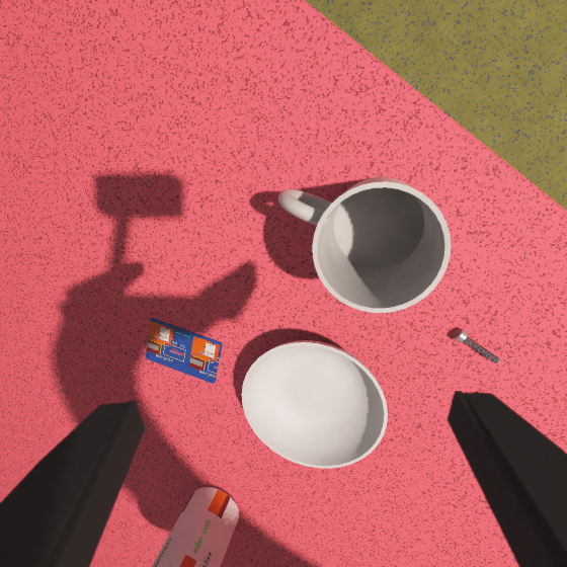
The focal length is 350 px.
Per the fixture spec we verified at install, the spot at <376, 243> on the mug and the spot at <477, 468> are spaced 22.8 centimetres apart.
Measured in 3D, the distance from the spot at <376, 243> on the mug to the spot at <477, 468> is 22.8 centimetres.
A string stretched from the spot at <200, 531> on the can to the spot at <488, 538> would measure 30.2 centimetres.
